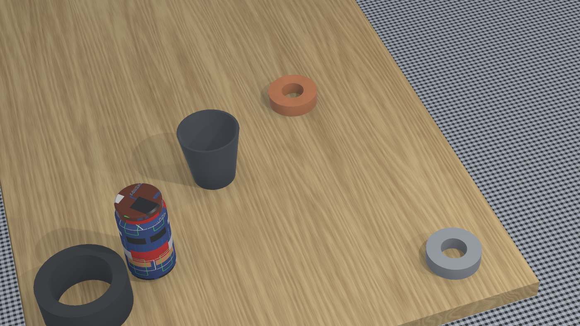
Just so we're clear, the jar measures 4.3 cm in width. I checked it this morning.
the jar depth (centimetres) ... 87
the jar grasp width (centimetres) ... 4.3
